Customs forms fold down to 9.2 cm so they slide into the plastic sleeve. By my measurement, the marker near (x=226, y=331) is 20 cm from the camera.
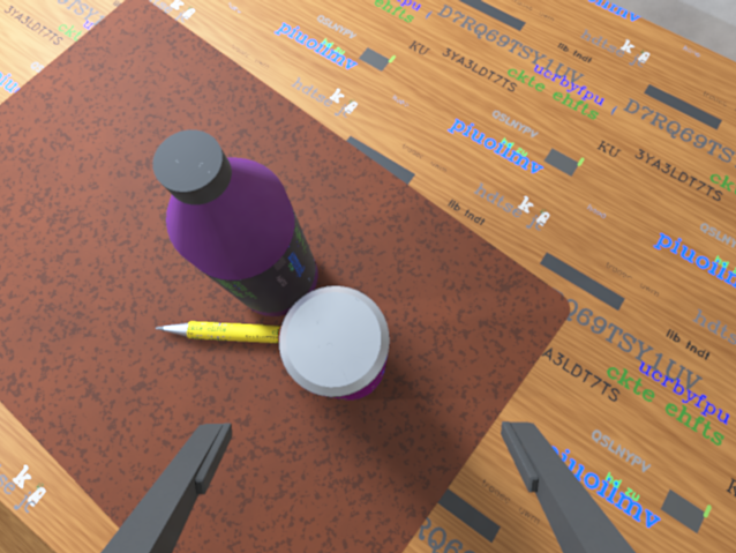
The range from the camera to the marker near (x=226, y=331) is 20 cm.
